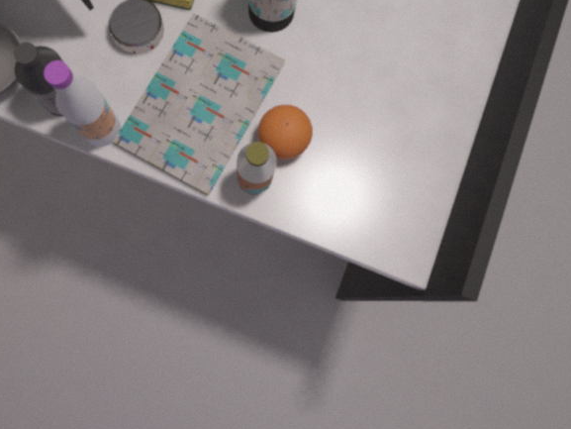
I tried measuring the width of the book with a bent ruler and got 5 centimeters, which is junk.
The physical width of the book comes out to 17 centimeters.
